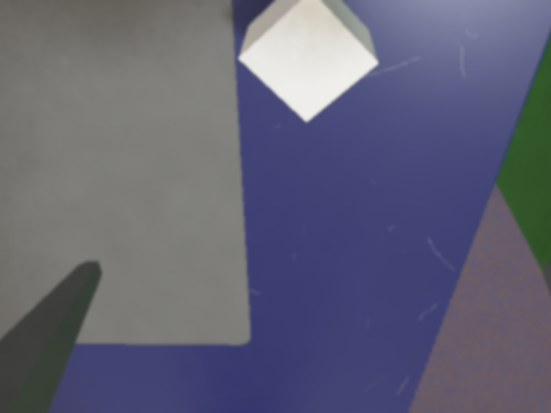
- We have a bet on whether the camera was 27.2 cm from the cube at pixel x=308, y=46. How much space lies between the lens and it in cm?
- ~19.8 cm.
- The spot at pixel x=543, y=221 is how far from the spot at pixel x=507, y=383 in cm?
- ~96 cm.
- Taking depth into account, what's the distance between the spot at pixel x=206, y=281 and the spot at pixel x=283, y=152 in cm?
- ~11 cm.
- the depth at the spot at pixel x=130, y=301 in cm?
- ~35.6 cm.
